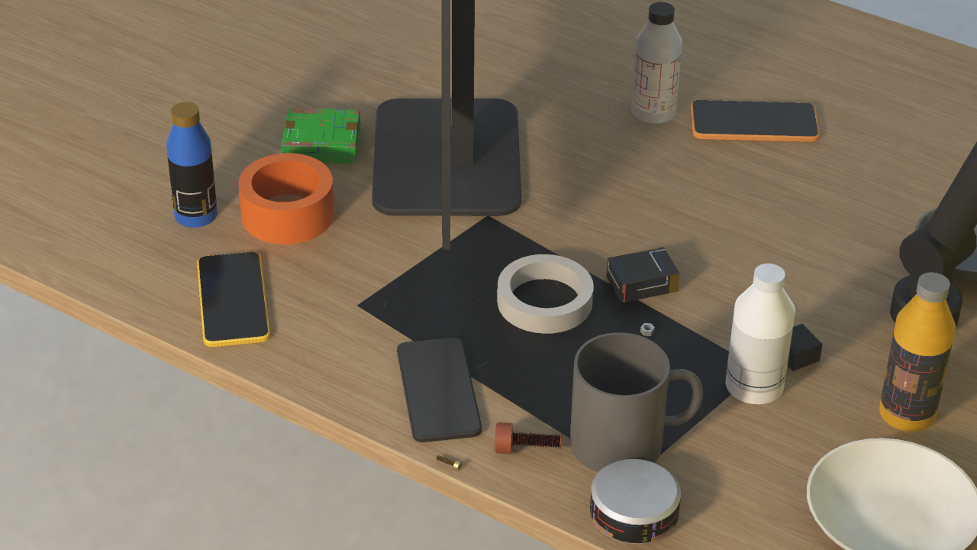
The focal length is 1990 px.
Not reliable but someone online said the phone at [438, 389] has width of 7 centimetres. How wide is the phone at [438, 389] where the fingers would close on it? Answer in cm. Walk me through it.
Depth: about 202.2 cm
Endpoints: (405, 395), (471, 383)
Apparent size = sqrt((471 - 405)^2 + (395 - 383)^2) = 67 px
Actual size = depth * apparent size / focal length = 202.2 * 67 / 1990 = 6.8 cm
